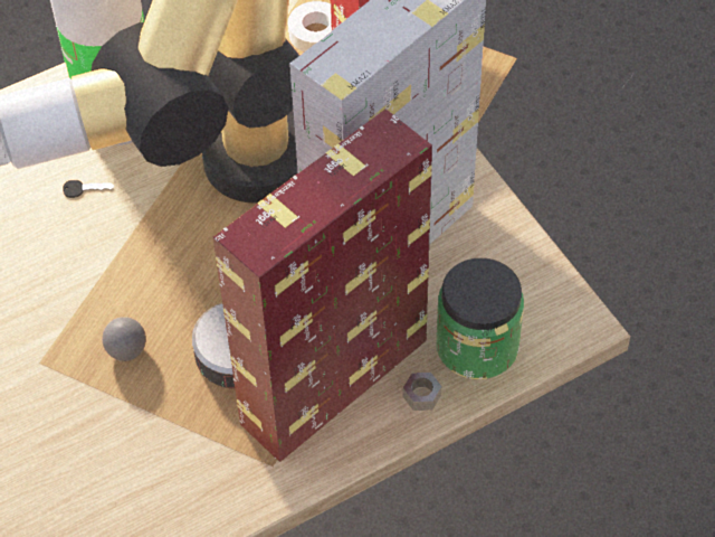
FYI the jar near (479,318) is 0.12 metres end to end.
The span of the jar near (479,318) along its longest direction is 0.12 metres.
